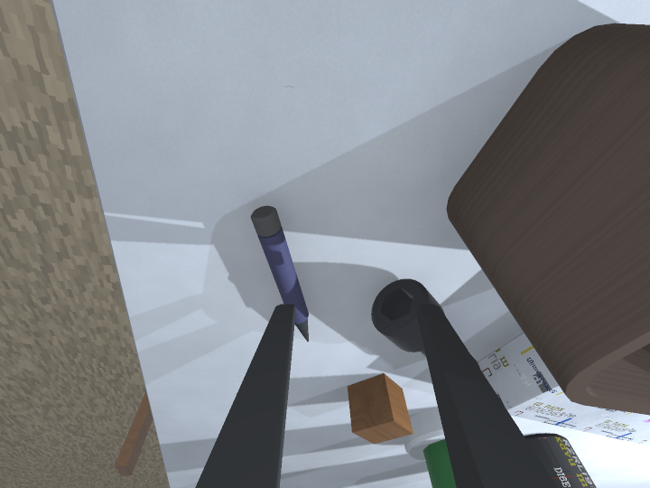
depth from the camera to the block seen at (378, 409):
199mm.
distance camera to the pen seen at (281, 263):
126mm.
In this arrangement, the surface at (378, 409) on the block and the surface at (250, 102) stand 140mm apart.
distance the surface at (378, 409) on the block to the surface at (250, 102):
140mm.
